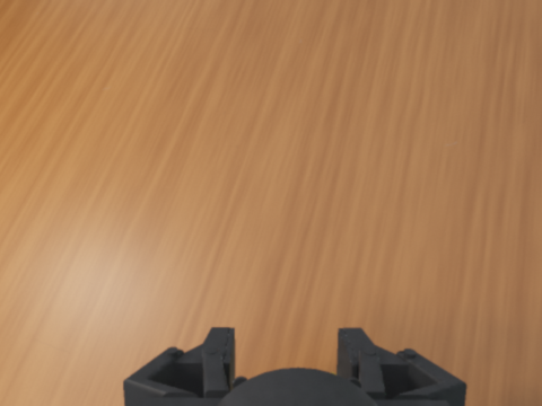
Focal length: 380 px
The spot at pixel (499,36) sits 12.7 inches from the camera.
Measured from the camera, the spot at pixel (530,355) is 9.1 inches away.
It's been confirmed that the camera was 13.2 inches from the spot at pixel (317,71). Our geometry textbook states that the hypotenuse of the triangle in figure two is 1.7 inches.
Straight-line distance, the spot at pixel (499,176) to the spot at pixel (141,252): 10.4 inches.
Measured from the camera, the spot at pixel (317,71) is 13.2 inches away.
